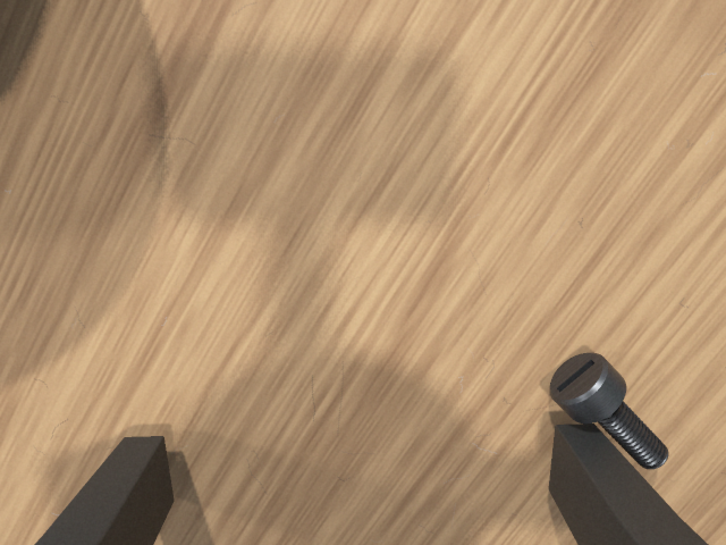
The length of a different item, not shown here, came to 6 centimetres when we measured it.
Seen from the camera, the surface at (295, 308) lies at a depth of 12 centimetres.
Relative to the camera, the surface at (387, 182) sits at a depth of 11 centimetres.
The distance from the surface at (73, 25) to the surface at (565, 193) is 11 centimetres.
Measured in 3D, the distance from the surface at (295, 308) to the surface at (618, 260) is 8 centimetres.
